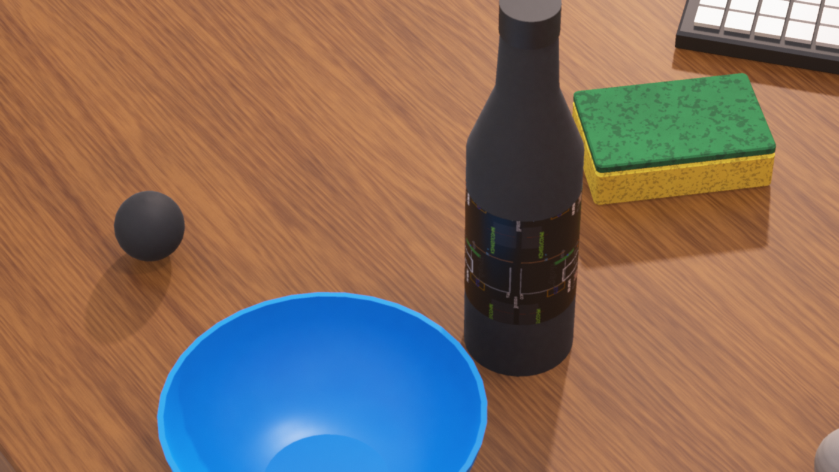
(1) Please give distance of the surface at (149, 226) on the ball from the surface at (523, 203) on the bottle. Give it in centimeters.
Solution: roughly 23.8cm
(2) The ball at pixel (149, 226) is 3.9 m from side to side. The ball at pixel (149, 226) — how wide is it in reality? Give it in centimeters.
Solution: Roughly 3.9cm. The 3.9 m figure must have the wrong number or unit.
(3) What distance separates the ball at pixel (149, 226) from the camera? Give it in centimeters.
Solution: I'd estimate 127.6cm.
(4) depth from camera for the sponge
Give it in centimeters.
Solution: Looks like 132.9cm.
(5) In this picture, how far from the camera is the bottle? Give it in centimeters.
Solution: Somewhere near 115cm.
